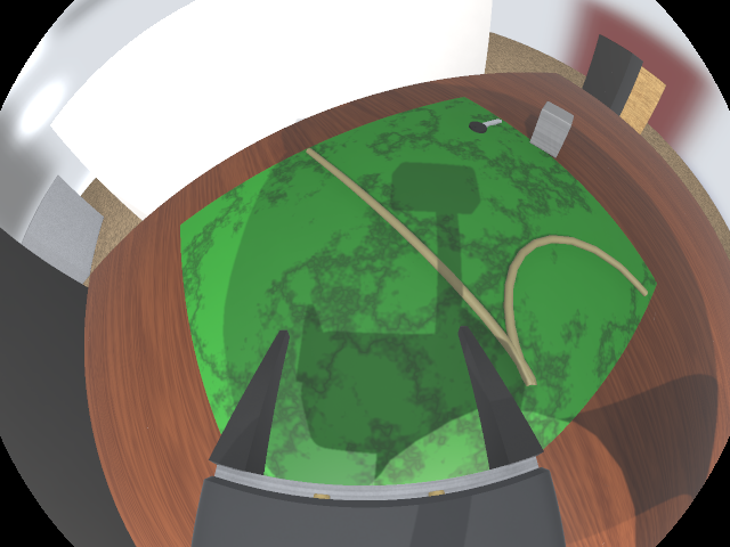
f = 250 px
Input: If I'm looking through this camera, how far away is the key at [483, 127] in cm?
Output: 22.1 centimetres
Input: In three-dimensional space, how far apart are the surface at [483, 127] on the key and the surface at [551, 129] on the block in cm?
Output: 7.8 centimetres
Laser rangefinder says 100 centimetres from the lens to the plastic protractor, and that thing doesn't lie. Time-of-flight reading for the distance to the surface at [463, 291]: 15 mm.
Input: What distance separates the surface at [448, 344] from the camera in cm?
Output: 14 centimetres
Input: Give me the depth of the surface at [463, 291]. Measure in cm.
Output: About 14.6 centimetres, going by the photo. Is 15 mm a typo?
